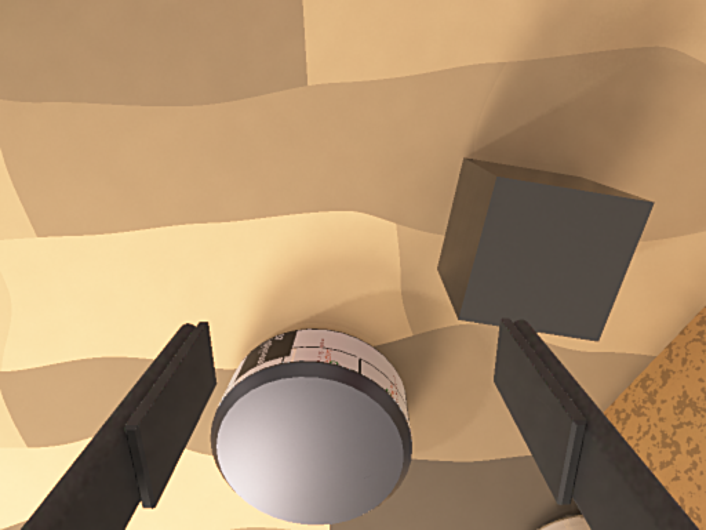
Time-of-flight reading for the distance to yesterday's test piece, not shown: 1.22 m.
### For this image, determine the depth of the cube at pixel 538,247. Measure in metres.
0.13

